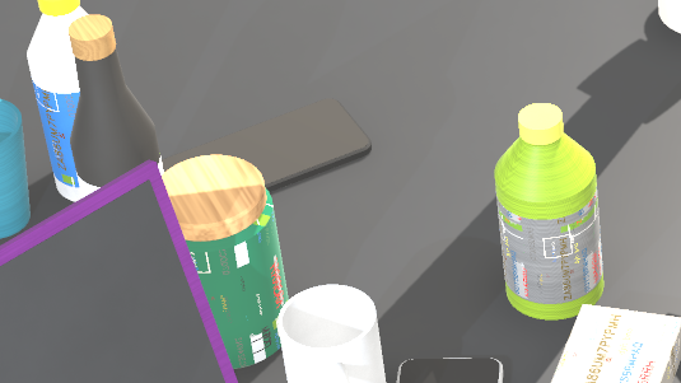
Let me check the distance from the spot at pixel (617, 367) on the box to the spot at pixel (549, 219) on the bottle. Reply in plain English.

It comes to 0.4 feet.

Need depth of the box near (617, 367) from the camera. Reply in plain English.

Close to 6.2 feet.

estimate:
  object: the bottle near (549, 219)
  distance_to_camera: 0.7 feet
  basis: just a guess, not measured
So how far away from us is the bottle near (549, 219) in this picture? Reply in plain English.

Looks like 6.3 feet.

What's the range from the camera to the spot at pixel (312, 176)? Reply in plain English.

7 feet from the camera.

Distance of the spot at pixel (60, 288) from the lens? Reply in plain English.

About 5.9 feet.

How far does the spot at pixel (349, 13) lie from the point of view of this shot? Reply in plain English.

That's 7.5 feet.

